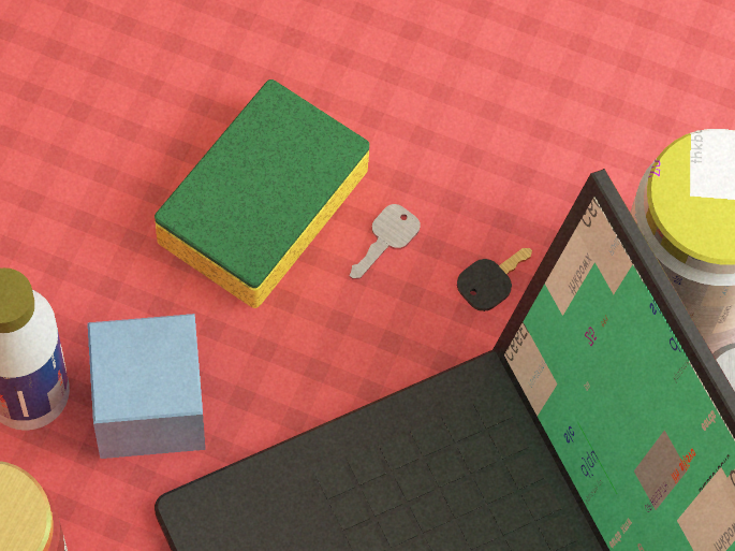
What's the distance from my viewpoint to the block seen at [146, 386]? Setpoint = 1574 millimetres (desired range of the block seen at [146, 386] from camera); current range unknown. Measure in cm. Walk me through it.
Physical size ≈ 5.6 cm
Edges: (91, 390), (200, 382)
Size in pixels = √((200 − 91)² + (390 − 382)²) = 109 px
Focal length ≈ 2300 px
Distance = focal length × physical size ÷ size in pixels = 2300 × 5.6 ÷ 109 = 118.2 cm
